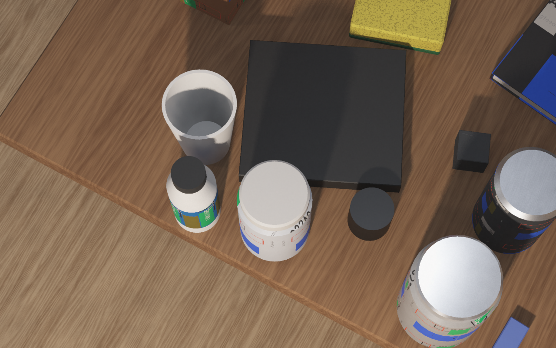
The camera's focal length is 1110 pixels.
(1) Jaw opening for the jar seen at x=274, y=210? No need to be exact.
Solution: approximately 6 cm
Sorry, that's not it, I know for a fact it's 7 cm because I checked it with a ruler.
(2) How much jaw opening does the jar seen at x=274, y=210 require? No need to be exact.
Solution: 7 cm
